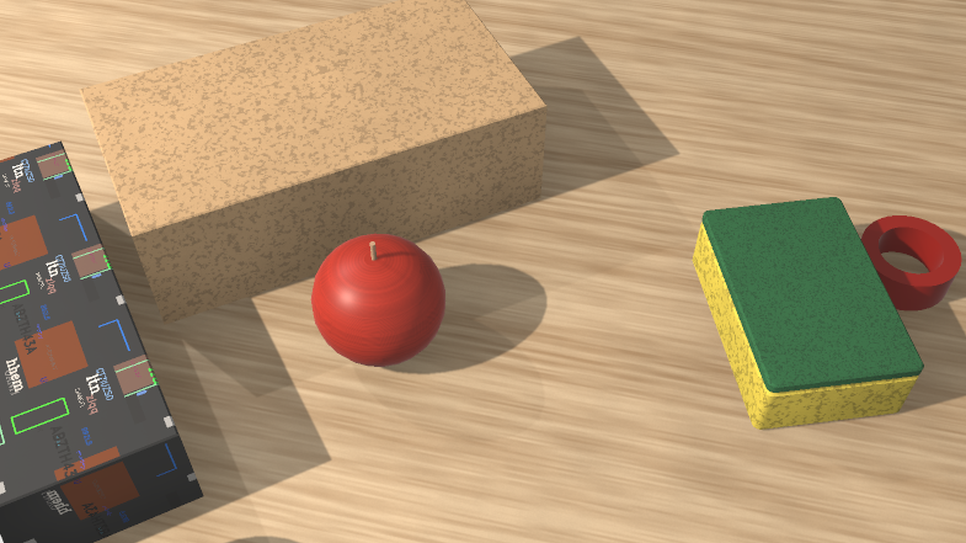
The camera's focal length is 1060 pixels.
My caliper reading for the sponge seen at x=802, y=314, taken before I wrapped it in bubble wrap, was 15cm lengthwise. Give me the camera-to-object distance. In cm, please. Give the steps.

Real size ≈ 15.0 cm (given)
Edges: (768, 205), (846, 417)
Apparent size = √((846 - 768)² + (417 - 205)²) = 226 px
Distance from the camera = focal length × real size / apparent size = 1060 × 15.0 / 226 = 70.4 cm
